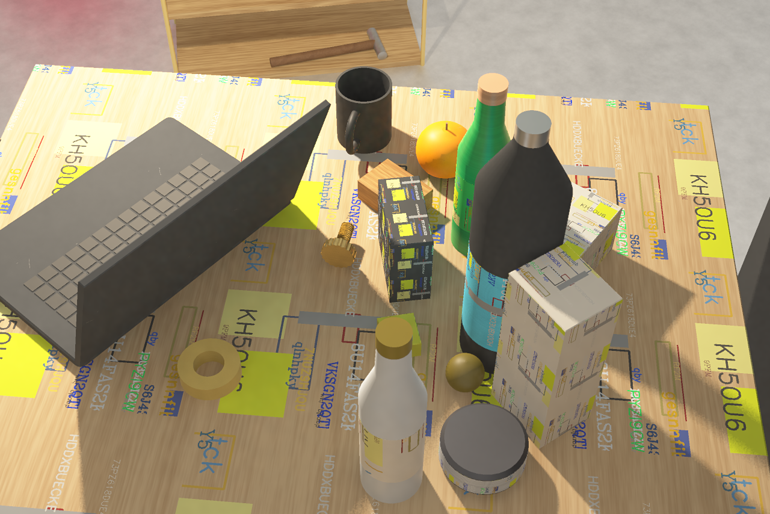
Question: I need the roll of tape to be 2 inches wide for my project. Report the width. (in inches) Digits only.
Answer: 2.5

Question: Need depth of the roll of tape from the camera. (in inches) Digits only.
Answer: 41.8

